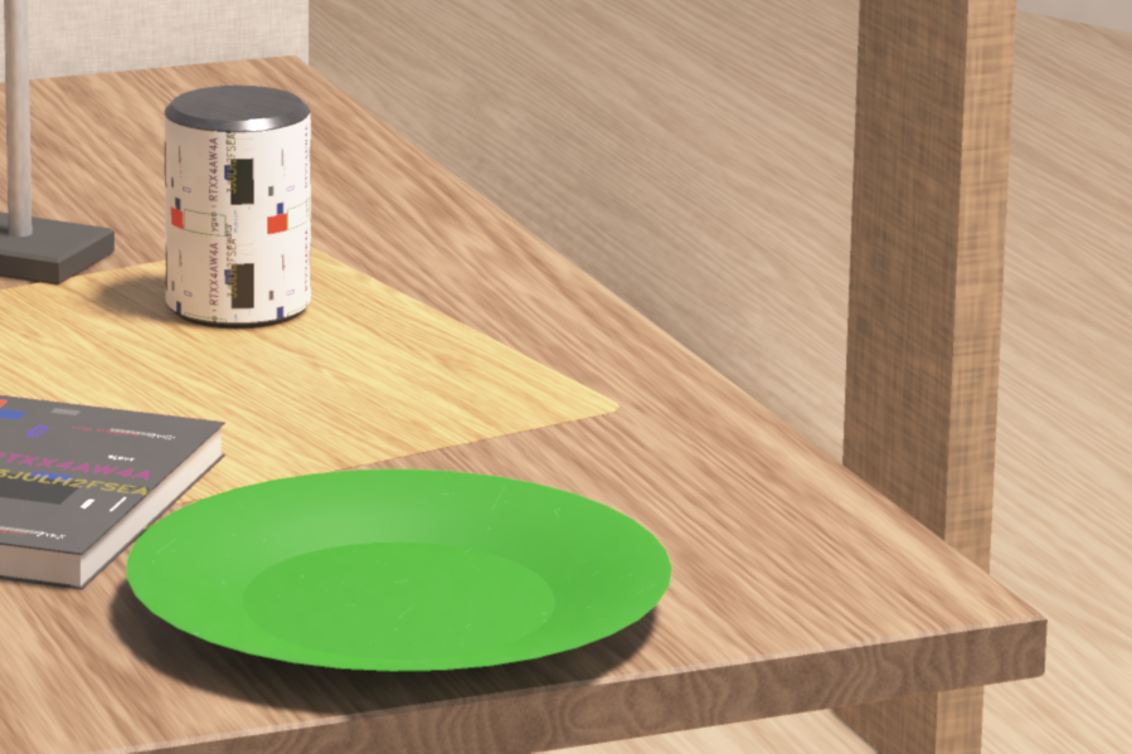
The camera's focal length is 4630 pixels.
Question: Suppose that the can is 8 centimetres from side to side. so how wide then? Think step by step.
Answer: True size = 8.0 cm (from the question)
Answer: 8.0 cm
